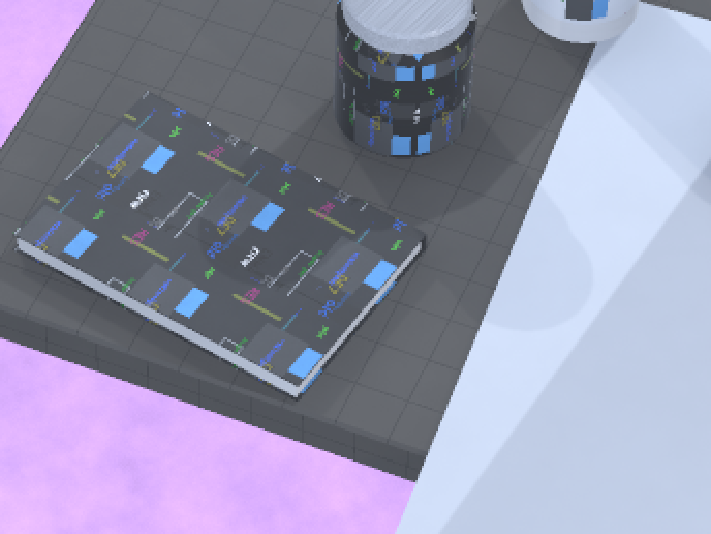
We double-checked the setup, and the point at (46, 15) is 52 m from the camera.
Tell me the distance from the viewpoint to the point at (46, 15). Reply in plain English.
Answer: I think there's been a mix-up: it looks like 2.99 m, not 52 m.
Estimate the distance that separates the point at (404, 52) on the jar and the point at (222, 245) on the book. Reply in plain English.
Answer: They're about 0.14 m apart.
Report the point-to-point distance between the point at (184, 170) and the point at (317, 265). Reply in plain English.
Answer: The distance is about 0.09 m.
